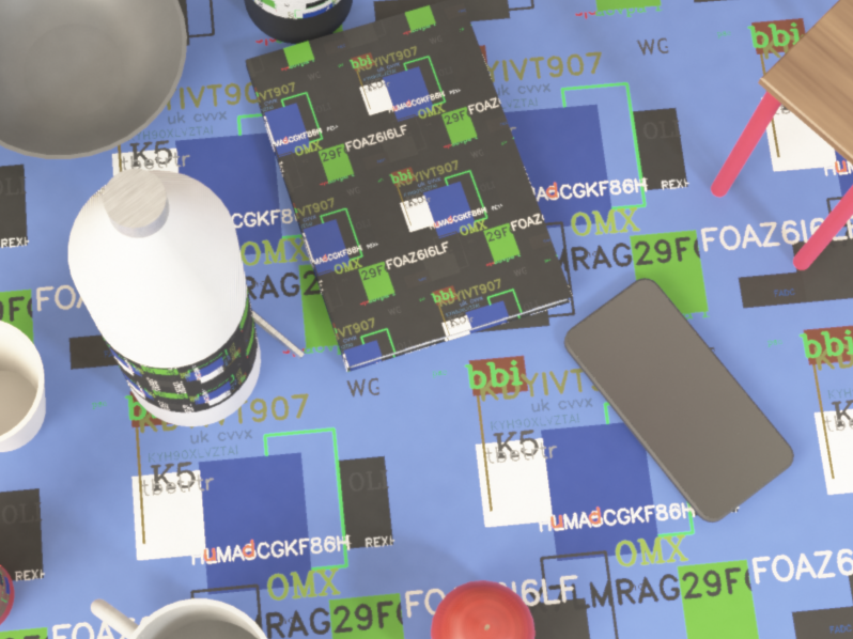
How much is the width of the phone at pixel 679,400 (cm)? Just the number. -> 7.5
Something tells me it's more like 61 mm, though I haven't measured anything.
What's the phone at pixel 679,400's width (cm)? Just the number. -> 7.5
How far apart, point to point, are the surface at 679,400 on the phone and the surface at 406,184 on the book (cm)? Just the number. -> 22.7
